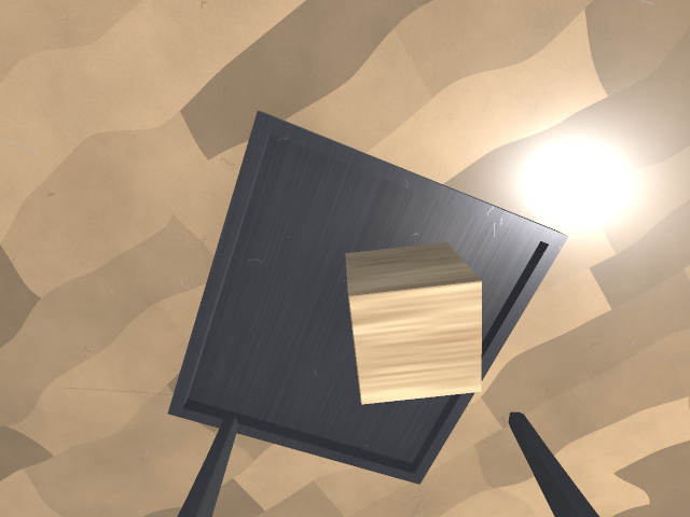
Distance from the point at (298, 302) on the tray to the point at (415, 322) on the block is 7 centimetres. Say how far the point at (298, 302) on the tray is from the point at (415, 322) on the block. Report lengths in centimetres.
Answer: 7
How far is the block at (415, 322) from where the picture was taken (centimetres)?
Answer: 14.5
